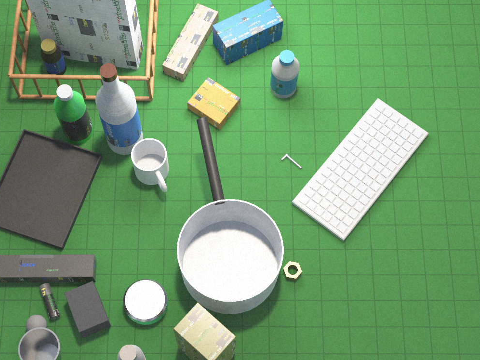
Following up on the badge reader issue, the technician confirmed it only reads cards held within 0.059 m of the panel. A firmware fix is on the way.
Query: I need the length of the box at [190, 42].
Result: ~0.18 m
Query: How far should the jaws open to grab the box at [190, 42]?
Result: ~0.06 m
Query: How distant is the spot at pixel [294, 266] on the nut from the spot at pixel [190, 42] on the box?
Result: ~0.54 m
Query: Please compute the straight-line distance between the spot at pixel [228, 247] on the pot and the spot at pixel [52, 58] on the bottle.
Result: ~0.54 m
